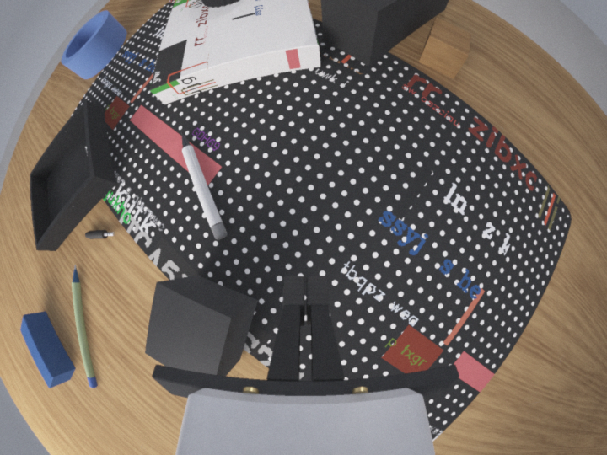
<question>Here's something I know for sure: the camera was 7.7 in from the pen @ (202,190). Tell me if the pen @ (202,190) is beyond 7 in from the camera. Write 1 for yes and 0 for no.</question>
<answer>1</answer>
